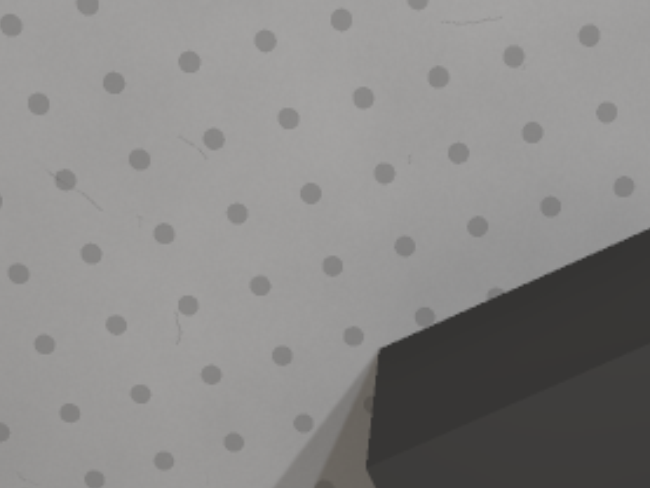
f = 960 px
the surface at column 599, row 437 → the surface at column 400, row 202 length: 0.07 m.
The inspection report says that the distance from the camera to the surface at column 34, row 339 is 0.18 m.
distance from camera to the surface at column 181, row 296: 0.18 m.
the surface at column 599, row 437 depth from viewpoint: 0.11 m.
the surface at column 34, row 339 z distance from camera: 0.18 m.
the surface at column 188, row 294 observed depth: 0.18 m.
